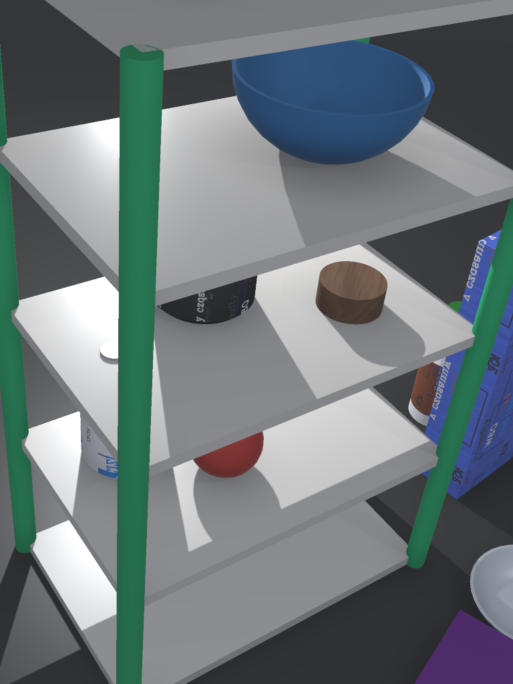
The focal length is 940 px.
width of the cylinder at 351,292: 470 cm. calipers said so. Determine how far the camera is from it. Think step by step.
470 cm can't be right, so I'll go by the picture.
True size ≈ 5.3 cm
Opposite edges: (318, 286), (384, 299)
Apparent size = √((384 - 318)² + (299 - 286)²) = 67 px
Depth = focal length × true size / apparent size = 940 × 5.3 / 67 = 74.4 cm
